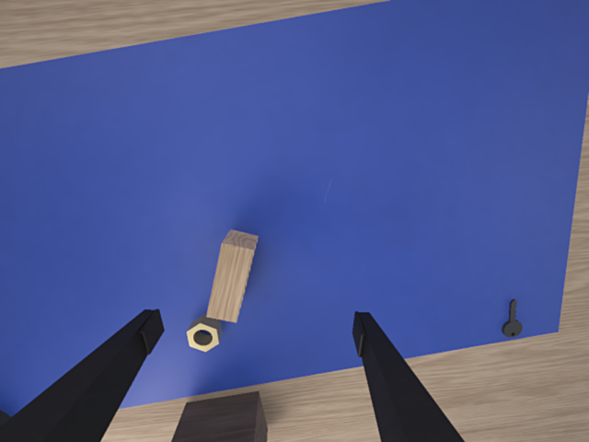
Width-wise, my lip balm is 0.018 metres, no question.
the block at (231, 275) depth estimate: 0.184 metres.
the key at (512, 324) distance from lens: 0.245 metres.
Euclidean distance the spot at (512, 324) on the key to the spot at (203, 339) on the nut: 0.294 metres.
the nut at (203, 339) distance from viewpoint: 0.231 metres.
